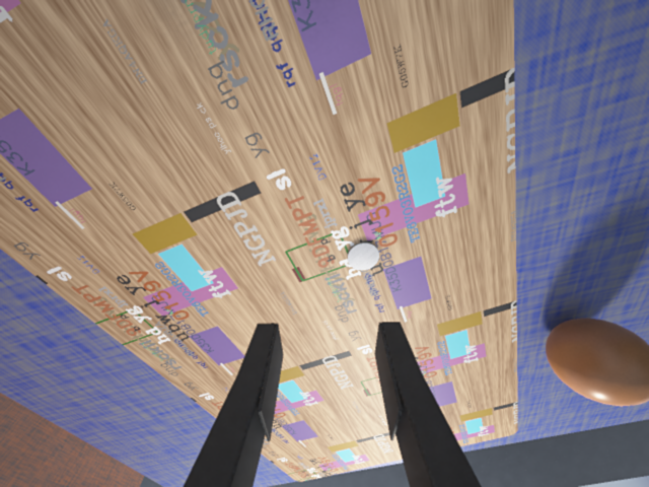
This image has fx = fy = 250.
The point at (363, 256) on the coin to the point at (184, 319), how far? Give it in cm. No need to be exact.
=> about 16 cm
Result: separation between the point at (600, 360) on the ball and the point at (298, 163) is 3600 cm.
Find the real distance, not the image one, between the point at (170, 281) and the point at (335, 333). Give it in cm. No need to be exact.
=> about 14 cm
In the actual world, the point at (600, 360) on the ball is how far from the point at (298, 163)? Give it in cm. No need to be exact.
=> I think there's been a mix-up: it looks like 27 cm, not 3600 cm.
